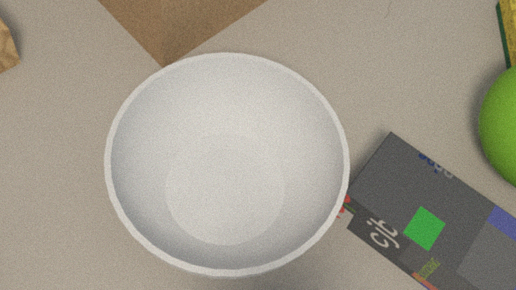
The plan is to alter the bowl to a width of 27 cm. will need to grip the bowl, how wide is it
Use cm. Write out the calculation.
Distance ≈ 32.7 cm
Endpoints: (144, 82), (309, 247)
Apparent size = sqrt((309 - 144)^2 + (247 - 82)^2) = 233 px
Focal length ≈ 680 px
Real size = distance * apparent size / focal length = 32.7 * 233 / 680 = 11.2 cm
